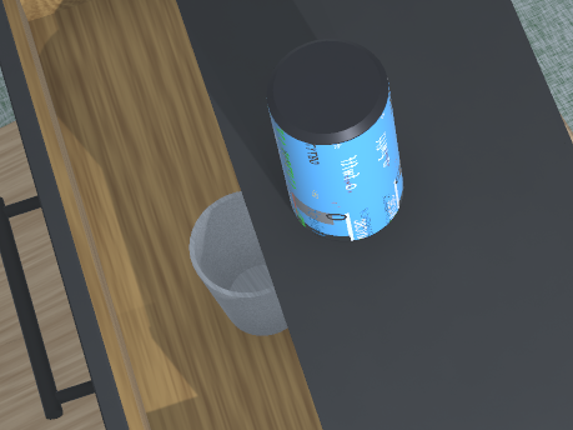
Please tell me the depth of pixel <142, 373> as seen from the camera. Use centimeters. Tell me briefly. About 142 cm.
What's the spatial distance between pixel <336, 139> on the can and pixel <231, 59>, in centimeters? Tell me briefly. It's about 19 cm.
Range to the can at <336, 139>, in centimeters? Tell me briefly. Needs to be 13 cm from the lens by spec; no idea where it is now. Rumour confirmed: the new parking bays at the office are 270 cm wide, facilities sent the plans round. The can at <336, 139> sits about 122 cm away.
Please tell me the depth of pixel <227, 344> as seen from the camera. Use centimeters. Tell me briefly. Close to 142 cm.
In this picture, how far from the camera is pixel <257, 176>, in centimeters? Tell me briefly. Depth: 135 cm.
